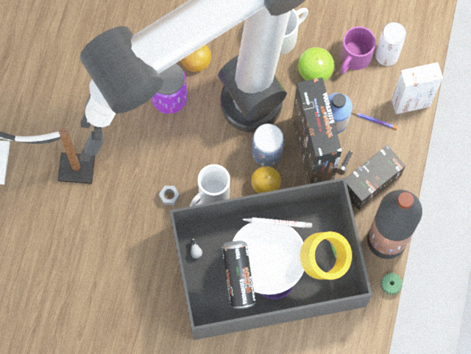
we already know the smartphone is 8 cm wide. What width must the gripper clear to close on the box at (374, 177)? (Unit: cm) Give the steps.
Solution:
Distance from the camera ≈ 276.8 cm
Edges: (363, 164), (383, 190)
Size in the image = √((383 - 363)² + (190 - 164)²) = 33 px
Focal length ≈ 1270 px
Real size = distance from the camera · size in the image / focal length = 276.8 · 33 / 1270 = 7.2 cm
